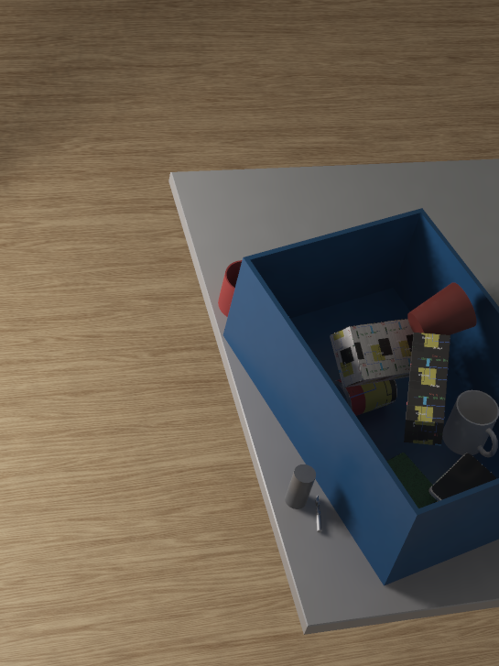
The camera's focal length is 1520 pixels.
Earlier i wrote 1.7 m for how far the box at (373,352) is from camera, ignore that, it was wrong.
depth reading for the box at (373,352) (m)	2.7
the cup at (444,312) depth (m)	2.7
